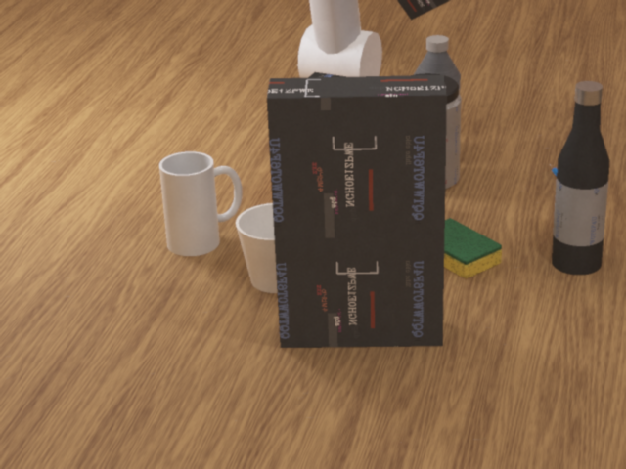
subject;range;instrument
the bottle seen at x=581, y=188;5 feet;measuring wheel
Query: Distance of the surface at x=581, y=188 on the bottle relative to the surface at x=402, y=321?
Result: Roughly 1 foot.
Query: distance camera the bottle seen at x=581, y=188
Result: 5 feet.
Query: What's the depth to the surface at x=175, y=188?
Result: Roughly 5 feet.
